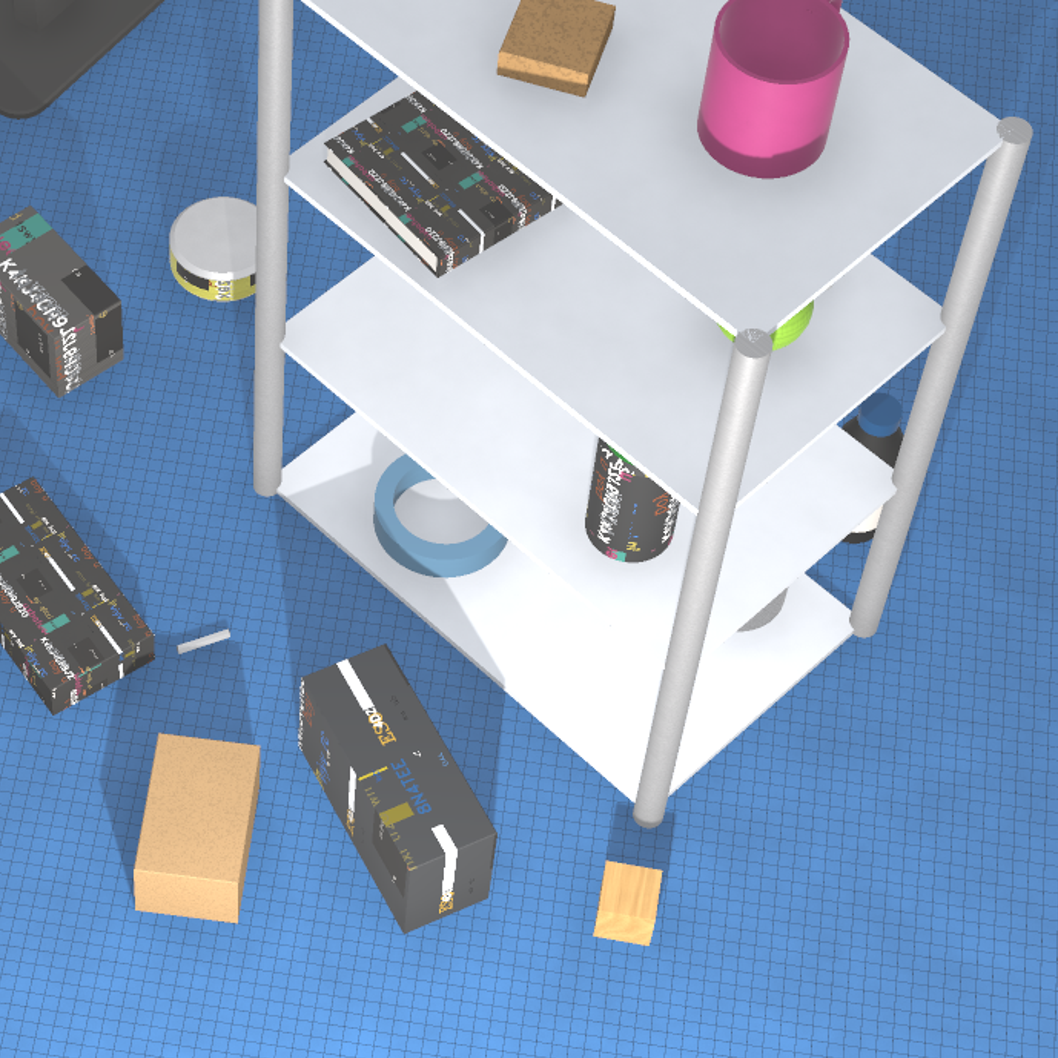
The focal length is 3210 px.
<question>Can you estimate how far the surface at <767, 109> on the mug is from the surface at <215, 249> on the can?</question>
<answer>0.75 m</answer>
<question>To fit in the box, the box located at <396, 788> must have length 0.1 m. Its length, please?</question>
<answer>0.19 m</answer>
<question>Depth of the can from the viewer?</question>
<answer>2.52 m</answer>
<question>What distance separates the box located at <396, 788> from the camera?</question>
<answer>2.18 m</answer>
